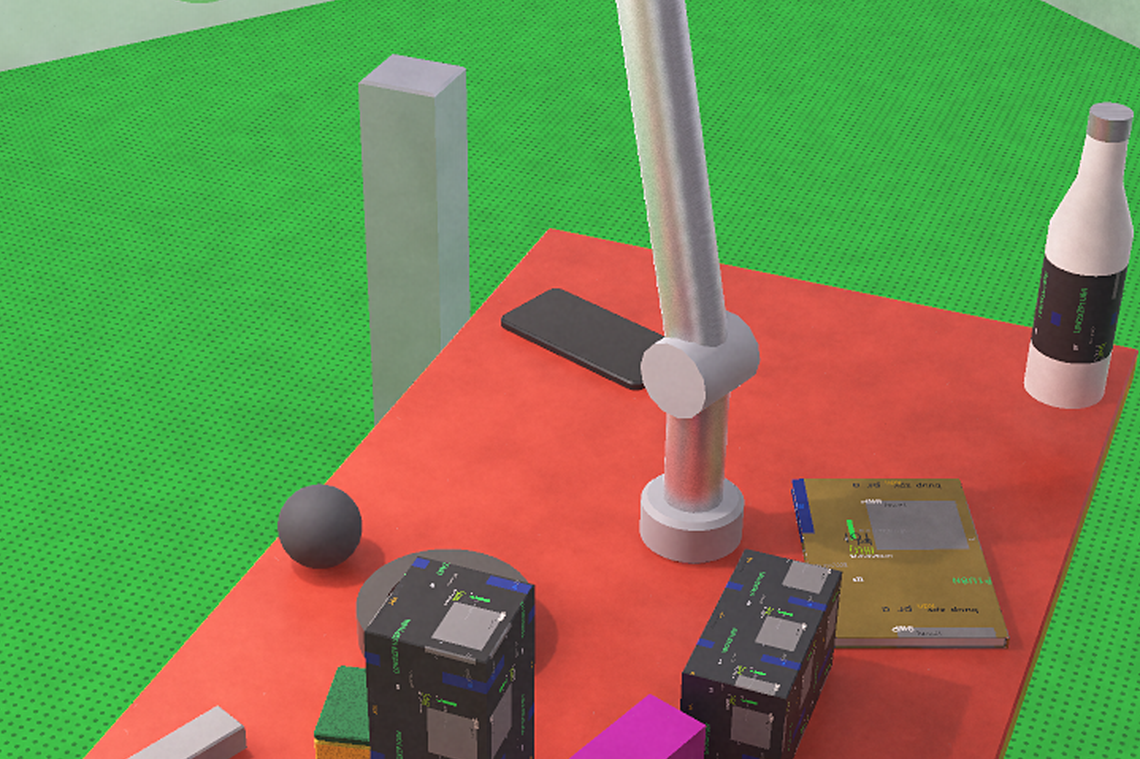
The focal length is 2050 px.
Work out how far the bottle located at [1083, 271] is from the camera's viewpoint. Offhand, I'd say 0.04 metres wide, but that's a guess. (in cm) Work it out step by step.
Actual size ≈ 5.9 cm
Endpoints: (1045, 248), (1128, 262)
Apparent size = √((1128 − 1045)² + (262 − 248)²) = 84 px
Depth = focal length × actual size / apparent size = 2050 × 5.9 / 84 = 144.0 cm
